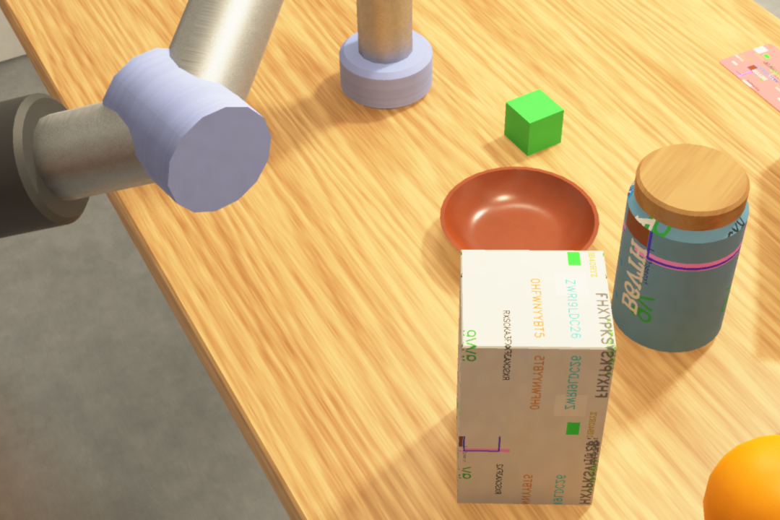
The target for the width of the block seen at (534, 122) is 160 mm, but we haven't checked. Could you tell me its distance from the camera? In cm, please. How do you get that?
Physical span ≈ 5.0 cm
Edge pixels: (504, 134), (563, 110)
Span in the image = √((563 - 504)² + (134 - 110)²) = 64 px
Focal length ≈ 1220 px
Depth = focal length × physical span / span in the image = 1220 × 5.0 / 64 = 95.3 cm
